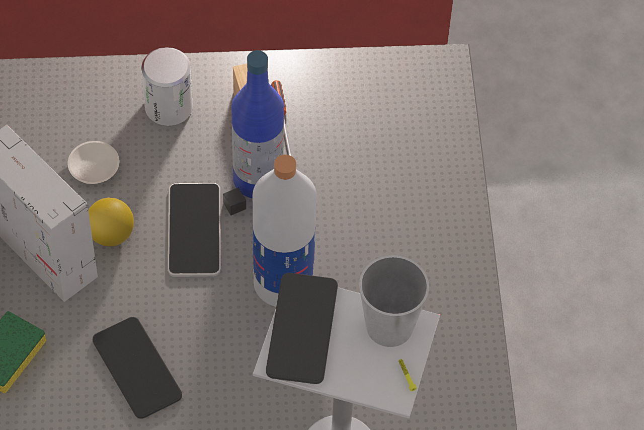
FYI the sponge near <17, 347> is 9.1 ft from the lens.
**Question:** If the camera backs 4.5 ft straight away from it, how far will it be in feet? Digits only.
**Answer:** 13.6

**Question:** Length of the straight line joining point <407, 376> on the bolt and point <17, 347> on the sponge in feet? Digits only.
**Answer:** 2.1

